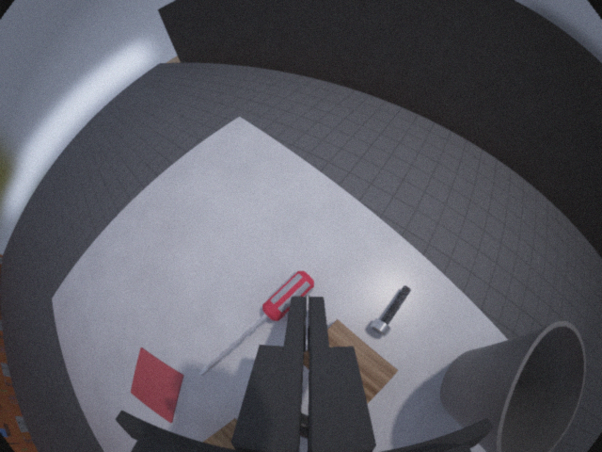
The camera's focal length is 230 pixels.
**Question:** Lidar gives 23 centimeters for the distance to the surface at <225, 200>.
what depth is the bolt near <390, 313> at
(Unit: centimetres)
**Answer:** 15.3 centimeters

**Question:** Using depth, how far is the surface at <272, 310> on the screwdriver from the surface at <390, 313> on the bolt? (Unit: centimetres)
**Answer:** 8.9 centimeters

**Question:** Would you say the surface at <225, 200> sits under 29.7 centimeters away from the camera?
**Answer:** yes

